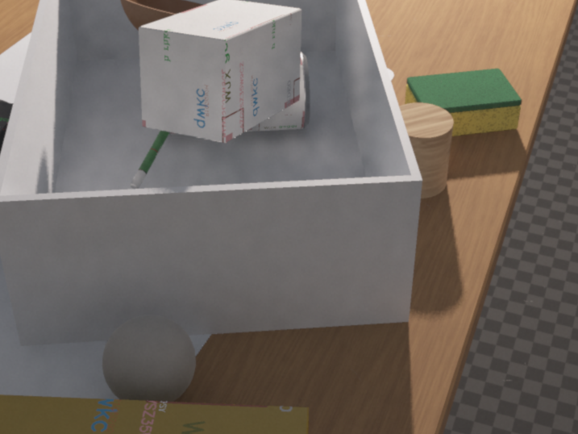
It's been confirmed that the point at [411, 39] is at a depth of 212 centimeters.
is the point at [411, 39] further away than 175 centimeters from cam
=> Yep
